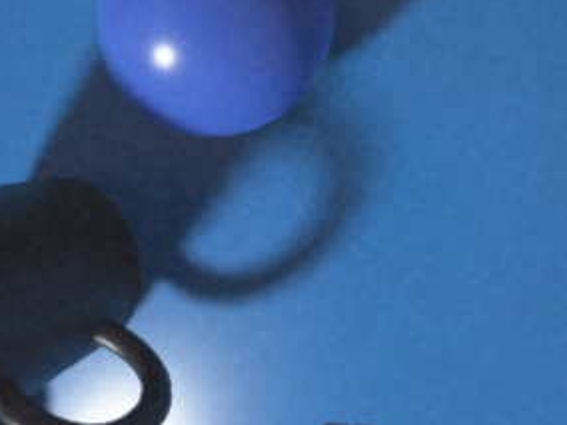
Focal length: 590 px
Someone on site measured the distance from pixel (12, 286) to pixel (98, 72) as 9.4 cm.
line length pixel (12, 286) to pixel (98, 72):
9.4 cm
